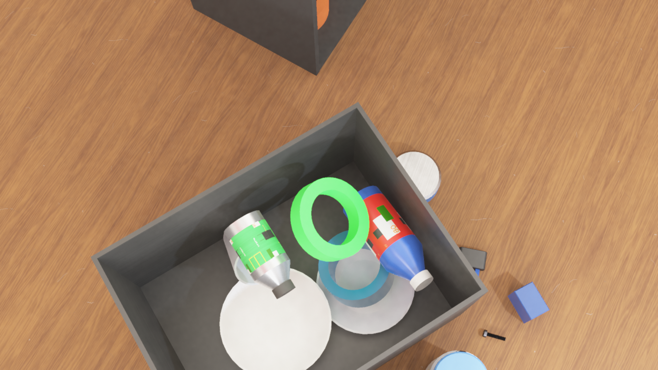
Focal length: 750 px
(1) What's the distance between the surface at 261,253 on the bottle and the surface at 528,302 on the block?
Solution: 40.2 cm
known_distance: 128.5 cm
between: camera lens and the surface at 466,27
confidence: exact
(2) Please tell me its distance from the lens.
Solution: 128.5 cm
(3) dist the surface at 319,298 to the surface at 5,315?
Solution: 48.2 cm
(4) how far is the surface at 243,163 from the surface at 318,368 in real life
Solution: 34.7 cm
